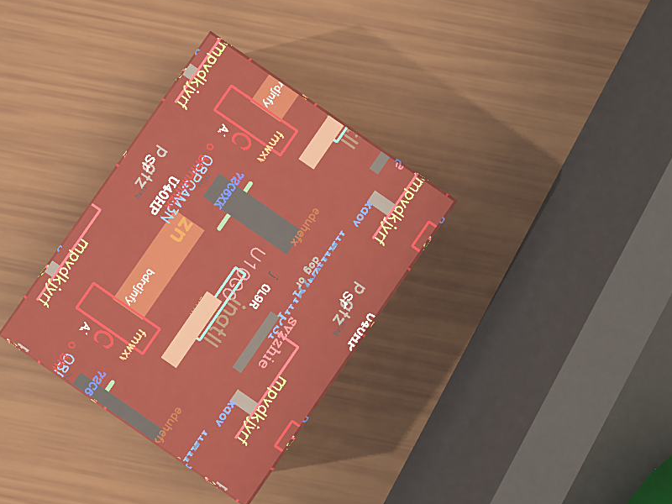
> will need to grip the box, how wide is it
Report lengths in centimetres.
I'd put it at 7.3 cm.
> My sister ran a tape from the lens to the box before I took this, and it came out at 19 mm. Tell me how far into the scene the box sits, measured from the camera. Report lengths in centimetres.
19 mm can't be right. It looks like about 18.8 cm.
